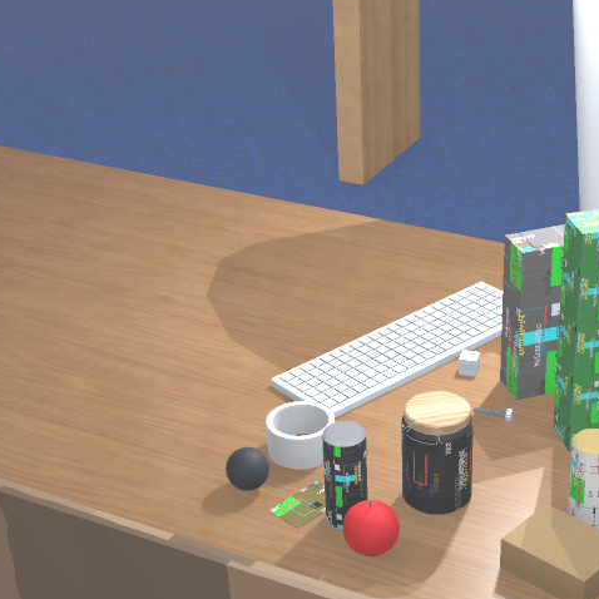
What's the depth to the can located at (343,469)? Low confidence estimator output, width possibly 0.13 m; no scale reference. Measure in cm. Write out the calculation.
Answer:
True span ≈ 5.0 cm
Edge pixels: (325, 476), (366, 474)
Span in the image = sqrt((366 - 325)^2 + (476 - 474)^2) = 41 px
Focal length ≈ 1400 px
Distance = focal length * true span / span in the image = 1400 * 5.0 / 41 = 170.7 cm
